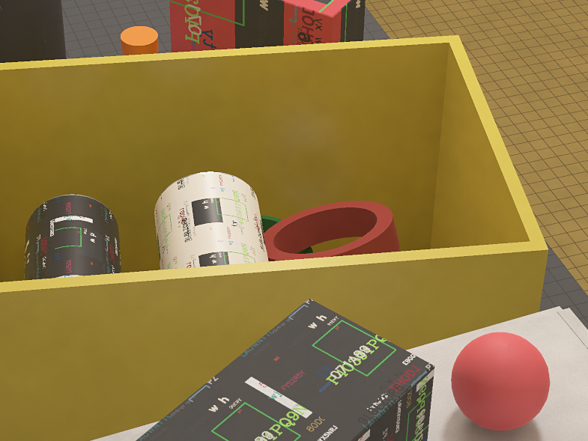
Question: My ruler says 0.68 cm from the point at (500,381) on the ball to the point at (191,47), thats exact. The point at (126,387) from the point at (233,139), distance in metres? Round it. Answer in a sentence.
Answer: That's roughly 0.27 metres.

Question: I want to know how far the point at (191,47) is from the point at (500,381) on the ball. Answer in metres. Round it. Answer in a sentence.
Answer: That 0.68 cm doesn't fit this picture. I'd estimate 0.68 metres.

